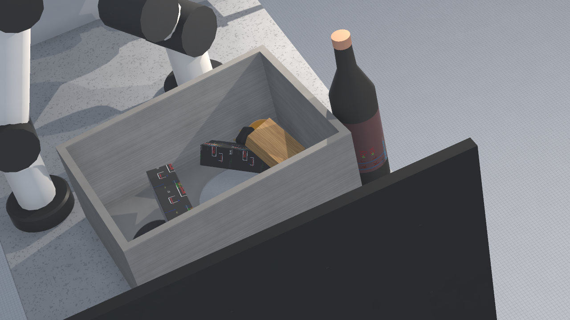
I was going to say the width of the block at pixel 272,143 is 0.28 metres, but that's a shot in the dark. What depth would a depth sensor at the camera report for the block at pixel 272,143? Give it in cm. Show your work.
True size ≈ 7.3 cm
Opposite edges: (255, 129), (288, 158)
Size in pixels = sqrt((288 - 255)^2 + (158 - 129)^2) = 44 px
Focal length ≈ 1190 px
Distance = focal length * true size / size in pixels = 1190 * 7.3 / 44 = 197.4 cm
